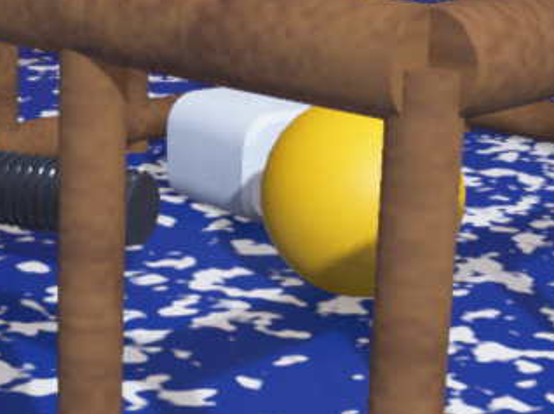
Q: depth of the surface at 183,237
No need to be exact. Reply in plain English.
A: The camera is 38 centimeters from the surface at 183,237.
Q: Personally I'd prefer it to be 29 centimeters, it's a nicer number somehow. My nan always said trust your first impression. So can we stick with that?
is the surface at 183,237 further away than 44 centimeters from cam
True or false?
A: False.
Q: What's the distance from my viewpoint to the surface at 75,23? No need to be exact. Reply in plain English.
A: 18 centimeters from the camera.
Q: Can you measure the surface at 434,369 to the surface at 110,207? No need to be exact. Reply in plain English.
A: Roughly 5 centimeters.
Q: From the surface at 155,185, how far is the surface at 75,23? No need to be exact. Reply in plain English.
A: Roughly 16 centimeters in a straight line.
